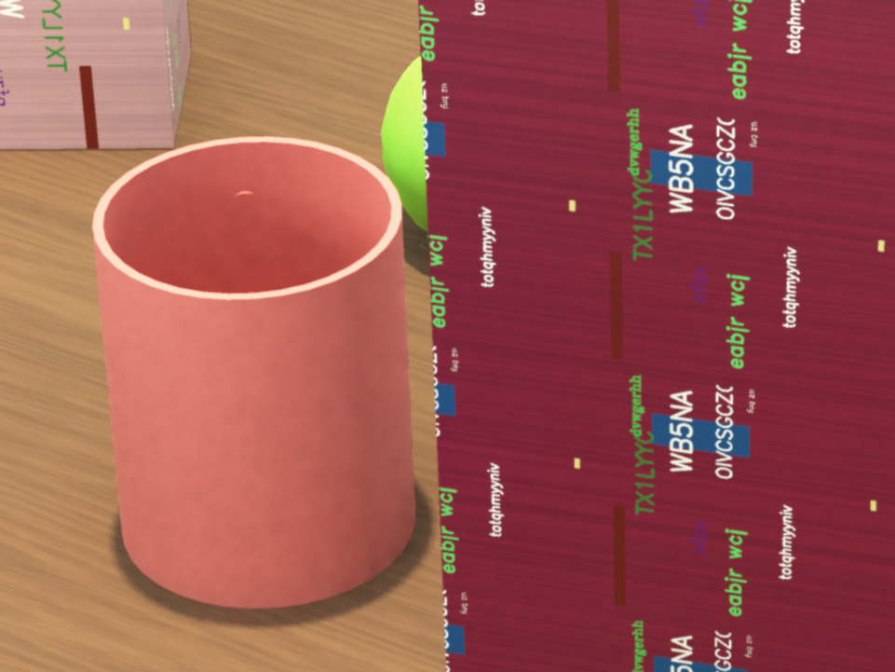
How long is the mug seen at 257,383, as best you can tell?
Looks like 0.14 metres.
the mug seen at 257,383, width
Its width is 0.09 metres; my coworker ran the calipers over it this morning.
The stated value is 0.09 metres.
